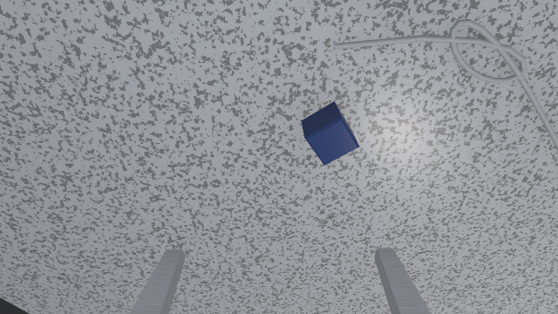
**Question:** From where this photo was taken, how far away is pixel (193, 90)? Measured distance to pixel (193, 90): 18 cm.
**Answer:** 18 cm

